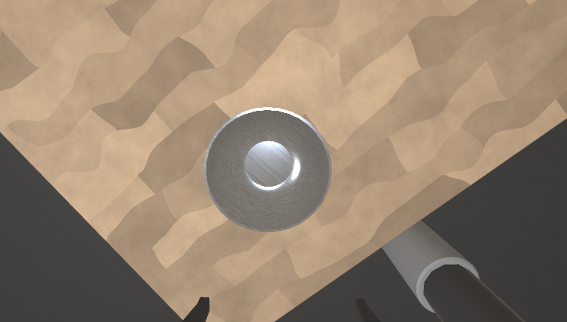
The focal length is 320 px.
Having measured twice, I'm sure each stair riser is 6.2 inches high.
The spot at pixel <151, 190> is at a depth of 17 inches.
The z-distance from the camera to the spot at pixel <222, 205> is 16 inches.
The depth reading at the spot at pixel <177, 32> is 16 inches.
